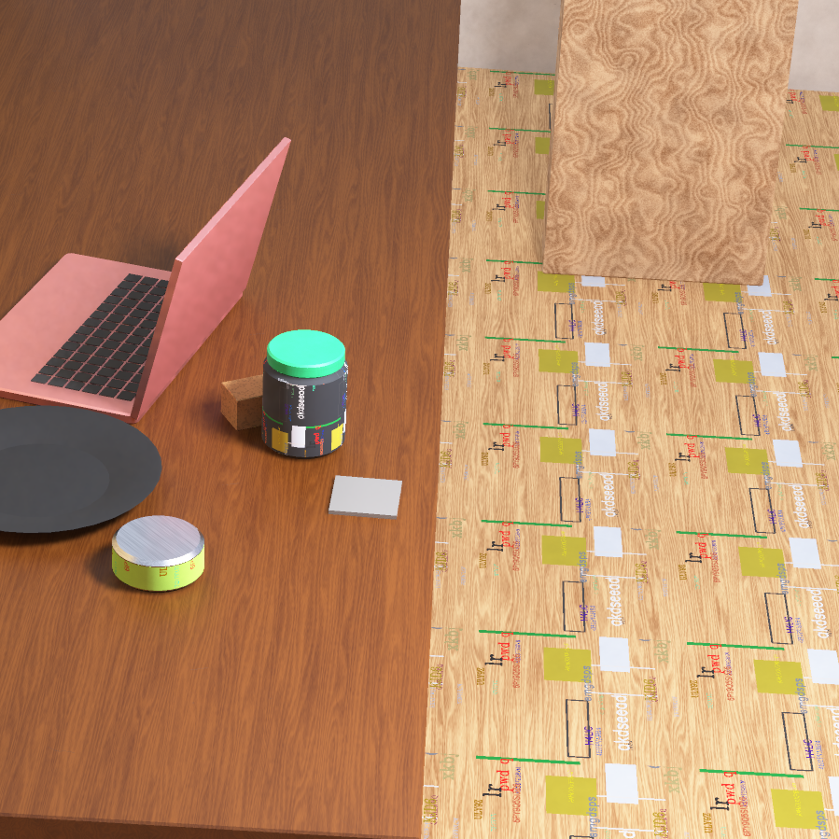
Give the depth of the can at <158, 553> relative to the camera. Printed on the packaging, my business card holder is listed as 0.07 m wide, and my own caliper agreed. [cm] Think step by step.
True size ~ 8.3 cm
Edge pixels: (112, 553), (203, 553)
Size in pixels = 203 - 112 = 91 px
Focal length ~ 2690 px
Distance from the camera = focal length * true size / size in pixels = 2690 * 8.3 / 91 = 245.4 cm
